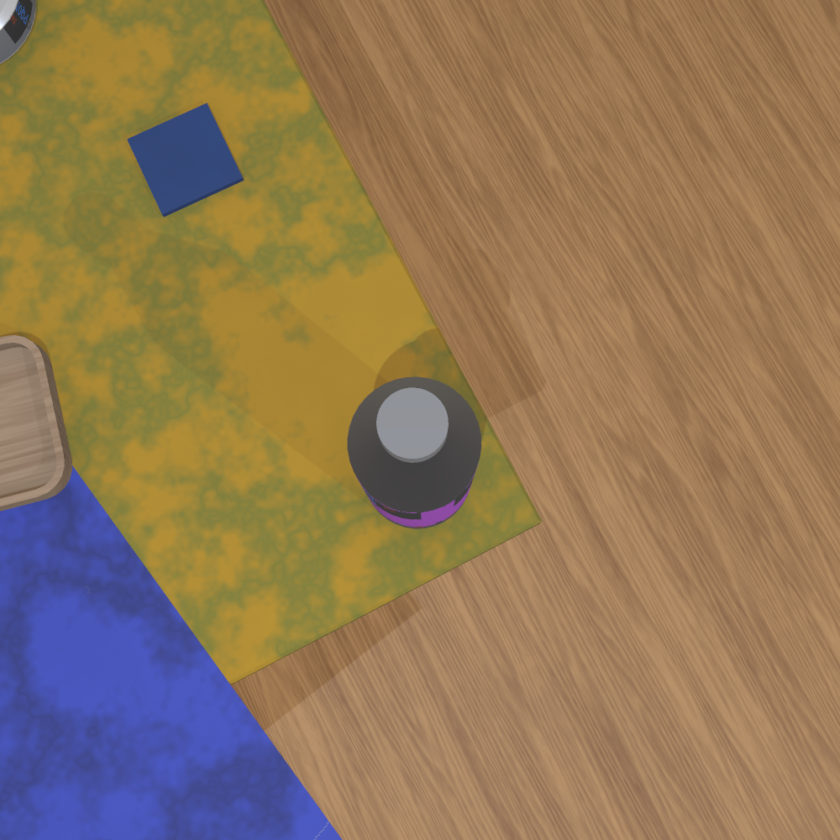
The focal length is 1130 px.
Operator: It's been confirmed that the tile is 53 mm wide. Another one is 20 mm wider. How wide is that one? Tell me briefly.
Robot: Going by the figure you gave, it's 73 mm.
